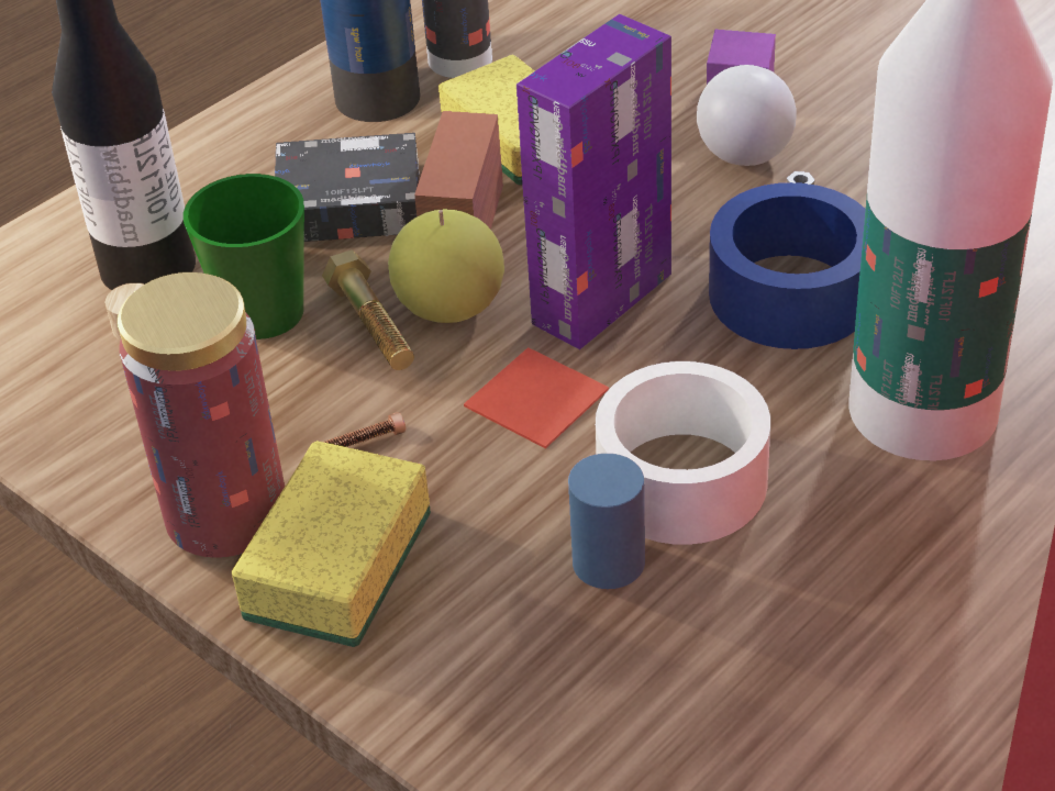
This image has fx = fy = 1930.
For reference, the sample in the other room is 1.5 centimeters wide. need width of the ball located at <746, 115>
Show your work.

Distance from the camera ≈ 127.3 cm
Edges: (697, 115), (796, 115)
Size in pixels = 796 - 697 = 99 px
Actual size = distance from the camera · size in pixels / focal length = 127.3 · 99 / 1930 = 6.5 cm
